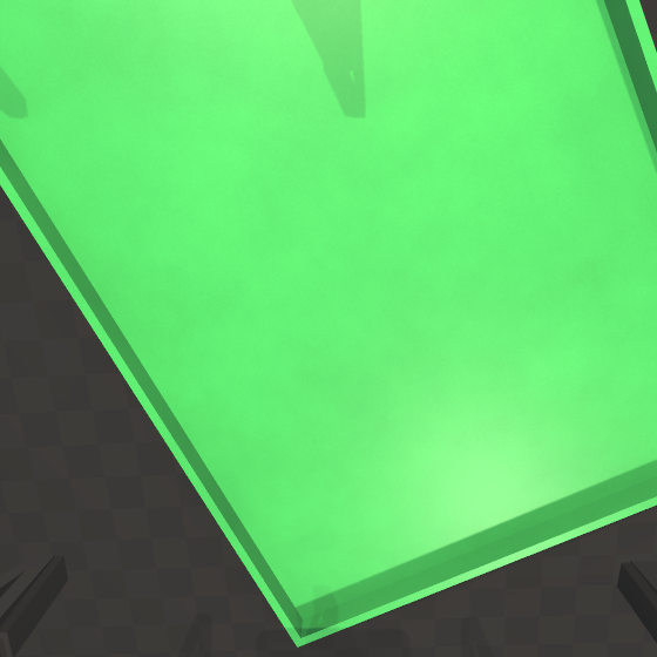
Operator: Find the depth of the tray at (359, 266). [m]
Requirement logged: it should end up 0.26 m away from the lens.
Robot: 0.197 m
